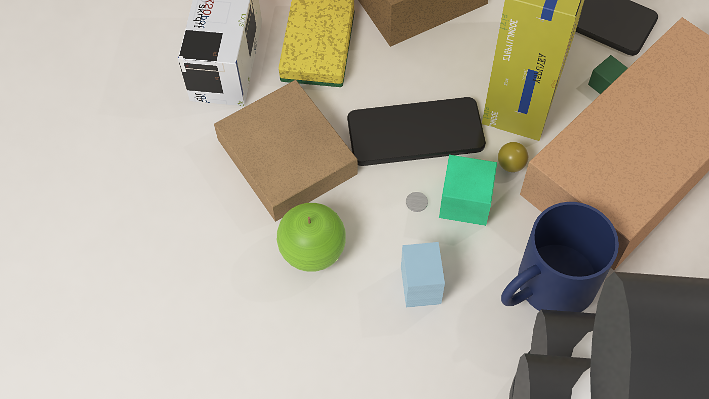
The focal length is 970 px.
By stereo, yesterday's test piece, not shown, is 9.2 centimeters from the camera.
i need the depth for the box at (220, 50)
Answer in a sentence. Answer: It's roughly 101.1 centimeters from the lens.
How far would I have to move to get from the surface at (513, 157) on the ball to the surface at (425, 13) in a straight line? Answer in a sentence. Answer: It's about 20.5 centimeters.
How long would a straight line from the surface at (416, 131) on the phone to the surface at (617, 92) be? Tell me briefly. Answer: Looks like 21.3 centimeters.
